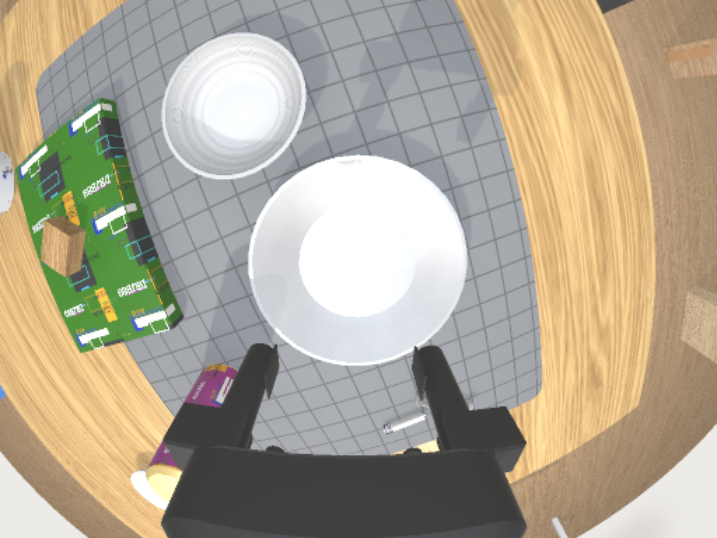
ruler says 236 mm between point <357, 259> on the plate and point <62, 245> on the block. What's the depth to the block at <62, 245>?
approx. 173 mm
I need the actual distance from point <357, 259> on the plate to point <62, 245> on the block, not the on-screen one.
236 mm
